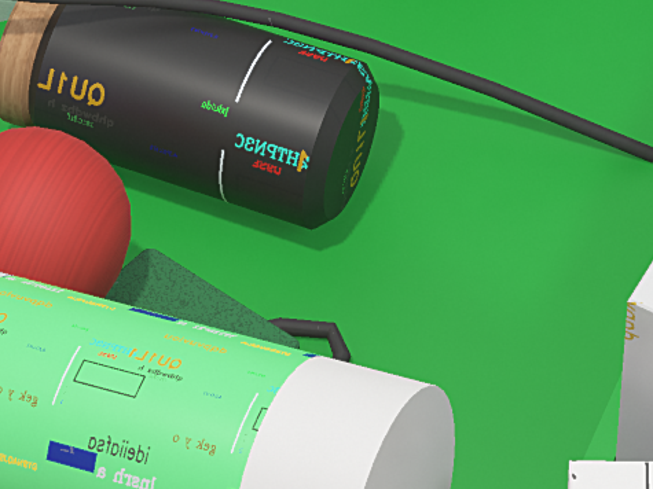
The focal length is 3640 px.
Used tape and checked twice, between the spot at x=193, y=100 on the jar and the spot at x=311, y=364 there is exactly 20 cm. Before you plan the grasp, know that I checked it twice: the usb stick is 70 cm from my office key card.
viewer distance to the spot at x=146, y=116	134.8 cm
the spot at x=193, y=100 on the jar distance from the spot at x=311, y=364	20 cm
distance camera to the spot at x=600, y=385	133.6 cm
